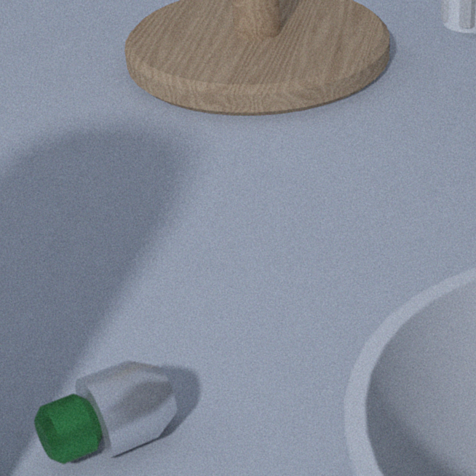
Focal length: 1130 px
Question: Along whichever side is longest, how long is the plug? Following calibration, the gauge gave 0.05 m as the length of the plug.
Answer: 0.05 m

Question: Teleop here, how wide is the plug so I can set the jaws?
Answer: 0.03 m

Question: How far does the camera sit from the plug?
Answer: 0.4 m

